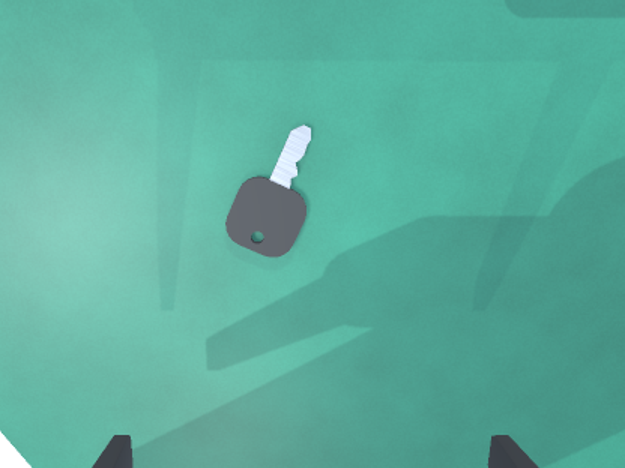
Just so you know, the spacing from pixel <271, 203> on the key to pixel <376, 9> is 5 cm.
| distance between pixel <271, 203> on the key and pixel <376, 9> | 5 cm |
